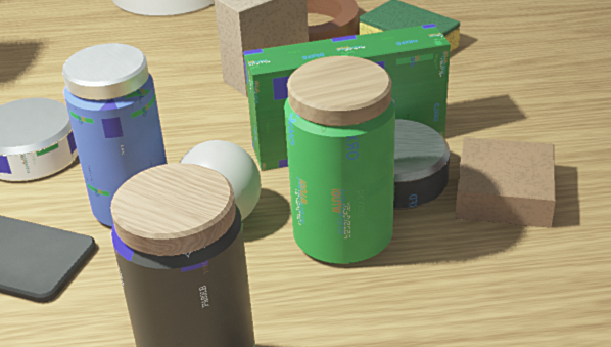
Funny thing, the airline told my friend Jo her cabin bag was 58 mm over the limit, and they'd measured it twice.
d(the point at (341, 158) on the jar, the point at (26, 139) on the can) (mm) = 295
